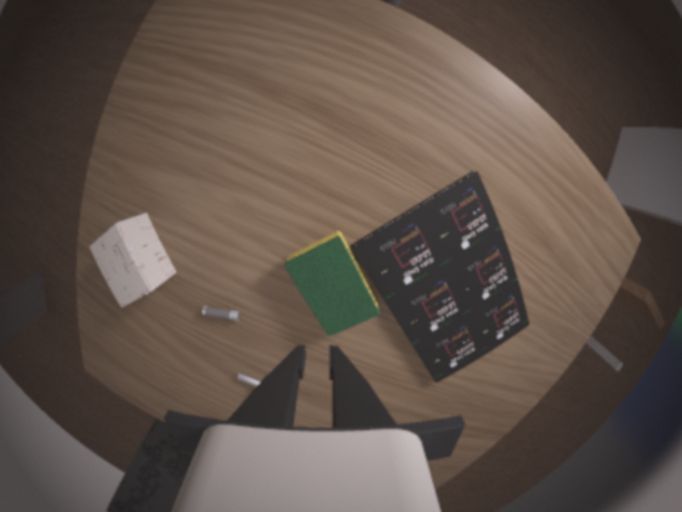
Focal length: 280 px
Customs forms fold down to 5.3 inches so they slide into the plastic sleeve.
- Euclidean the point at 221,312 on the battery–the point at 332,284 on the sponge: 5.2 inches.
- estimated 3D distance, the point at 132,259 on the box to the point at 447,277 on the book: 12.6 inches.
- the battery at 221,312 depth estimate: 11.2 inches.
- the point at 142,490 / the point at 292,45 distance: 71.1 inches.
